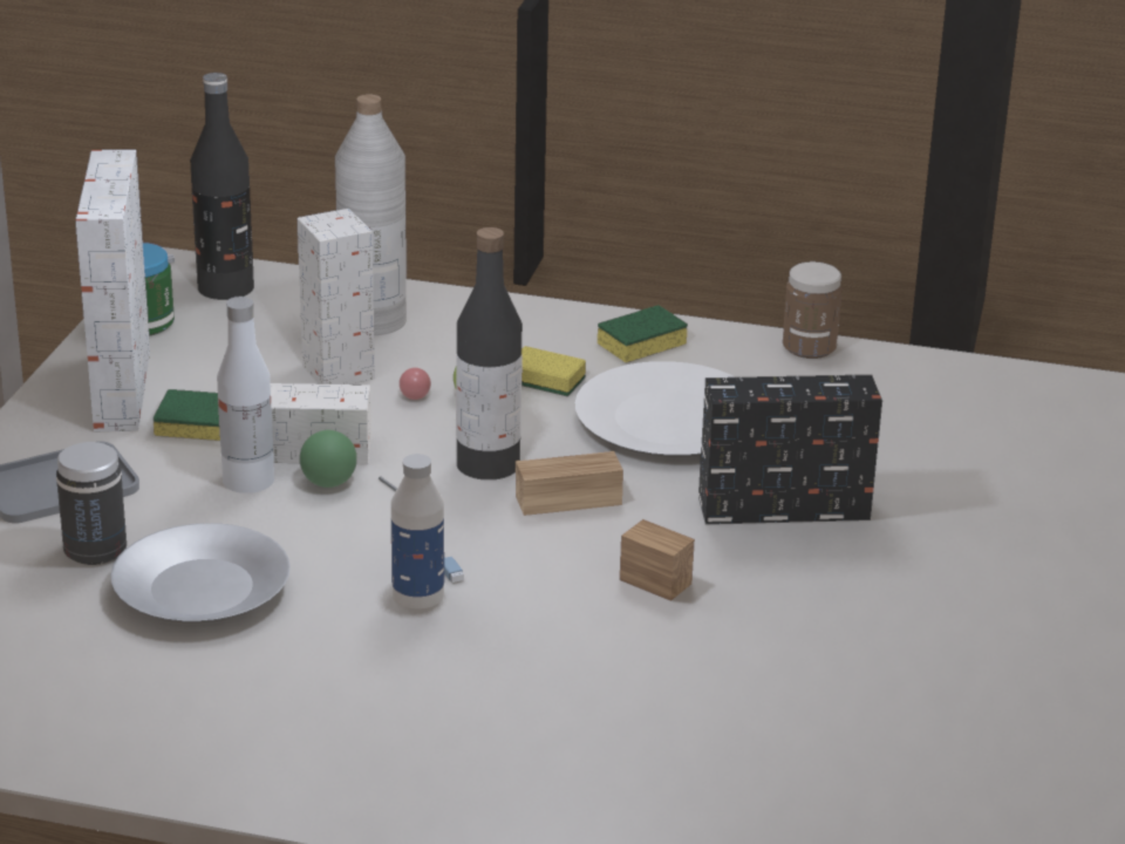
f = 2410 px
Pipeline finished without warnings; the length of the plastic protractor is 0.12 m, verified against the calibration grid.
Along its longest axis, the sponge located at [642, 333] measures 0.11 m.
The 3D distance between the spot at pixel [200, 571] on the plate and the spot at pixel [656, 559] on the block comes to 0.5 m.
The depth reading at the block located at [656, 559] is 2.59 m.
